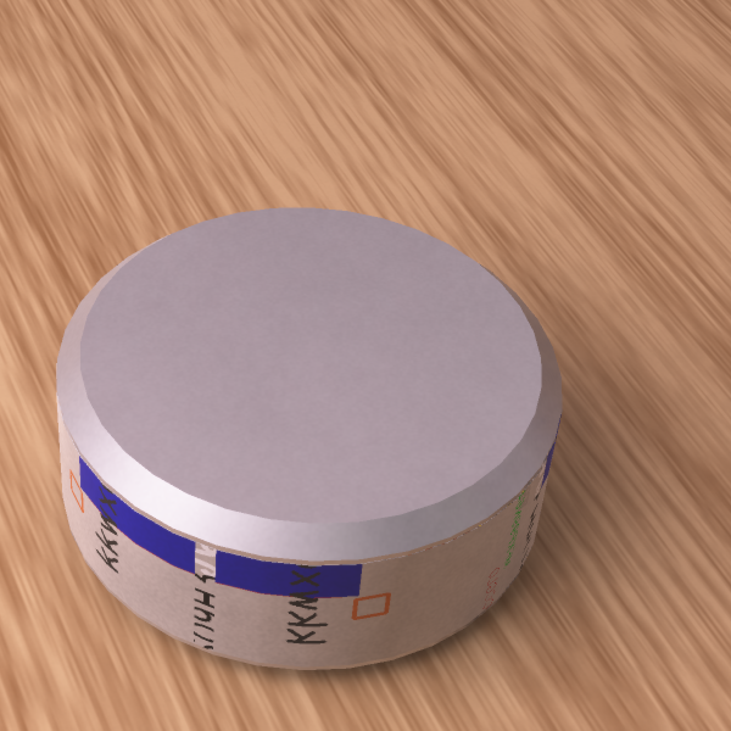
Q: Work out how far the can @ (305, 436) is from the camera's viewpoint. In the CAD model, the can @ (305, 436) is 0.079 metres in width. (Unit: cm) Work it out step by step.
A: Physical size = 7.9 cm (your figure)
Endpoints: (60, 438), (556, 438)
Size in the image = 556 - 60 = 496 px
Focal length ~ 1770 px
Depth = focal length * physical size / size in the image = 1770 * 7.9 / 496 = 28.2 cm
